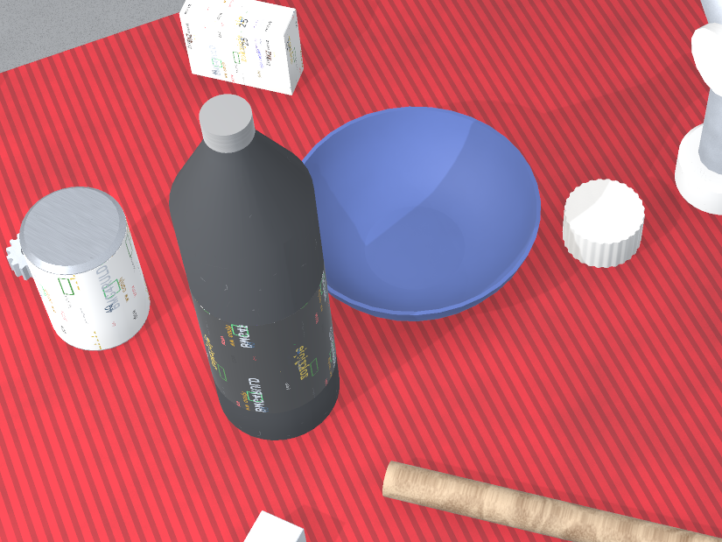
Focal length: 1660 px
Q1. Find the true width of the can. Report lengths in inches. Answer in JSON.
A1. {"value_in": 3}

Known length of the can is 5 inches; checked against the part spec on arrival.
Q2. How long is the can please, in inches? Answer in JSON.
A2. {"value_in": 5}

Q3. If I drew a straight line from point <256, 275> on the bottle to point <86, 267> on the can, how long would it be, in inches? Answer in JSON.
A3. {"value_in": 7}

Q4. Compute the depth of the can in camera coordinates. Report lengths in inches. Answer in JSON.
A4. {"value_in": 45}

